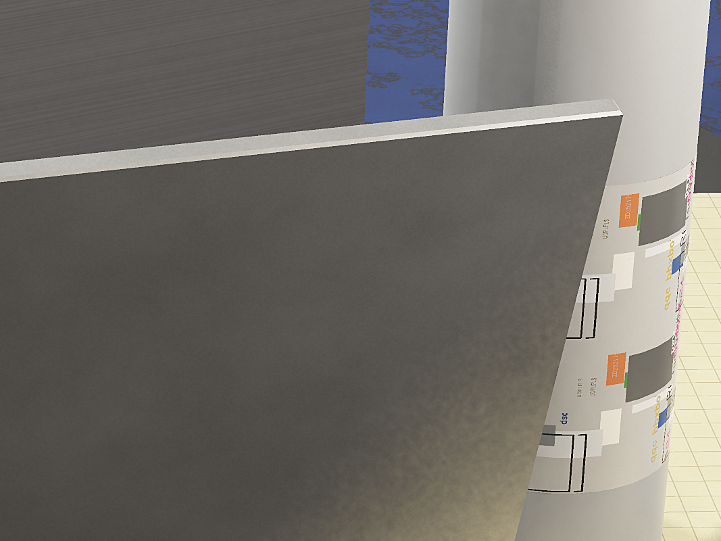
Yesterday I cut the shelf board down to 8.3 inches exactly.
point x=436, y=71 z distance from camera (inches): 159.6
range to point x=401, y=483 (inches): 40.4
